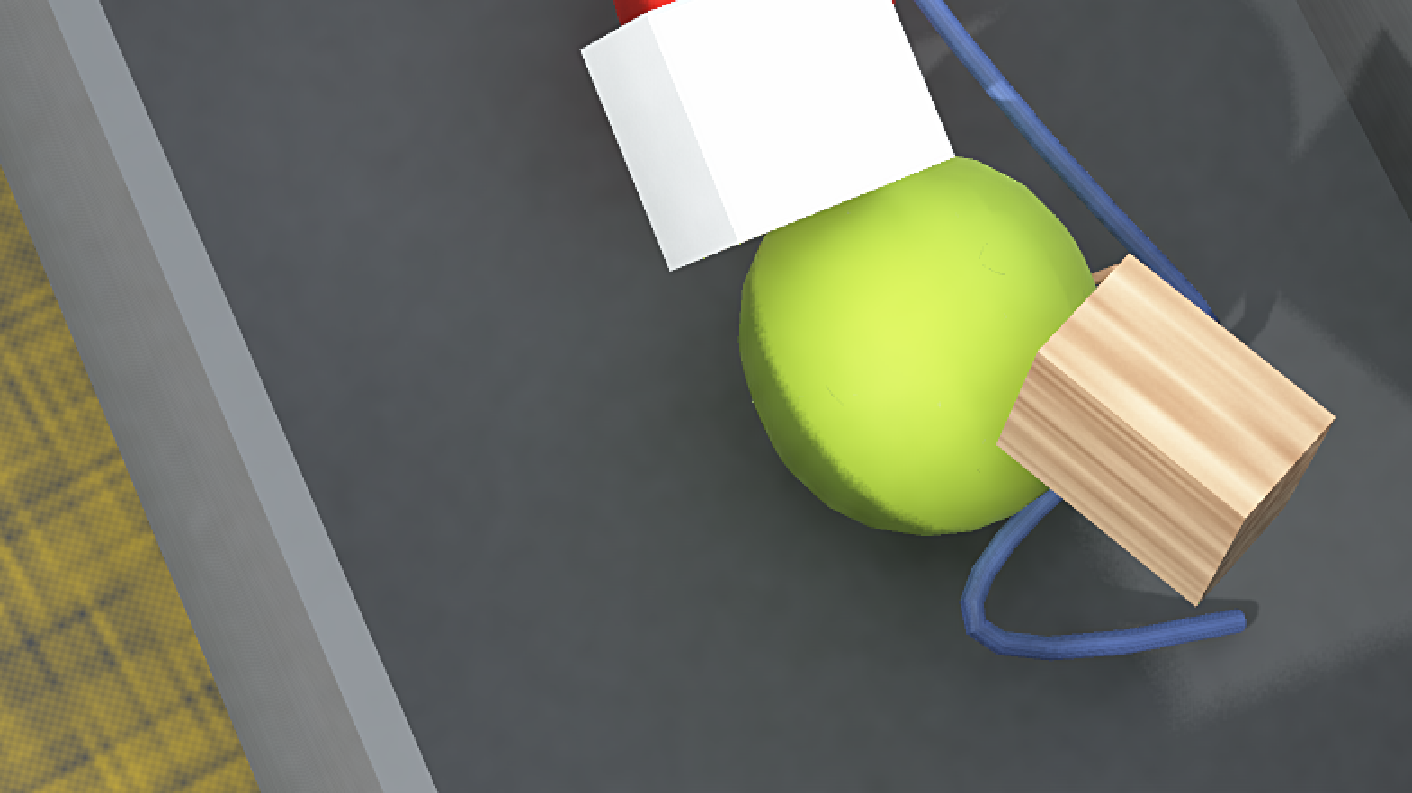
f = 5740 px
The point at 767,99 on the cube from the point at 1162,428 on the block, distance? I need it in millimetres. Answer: About 103 mm, straight-line.
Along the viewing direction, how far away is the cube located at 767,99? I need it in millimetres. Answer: It's roughly 1161 mm from the lens.
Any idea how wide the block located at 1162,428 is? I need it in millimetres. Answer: About 59 mm across.
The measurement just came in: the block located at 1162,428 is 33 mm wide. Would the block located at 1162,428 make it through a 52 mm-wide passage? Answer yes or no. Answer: yes
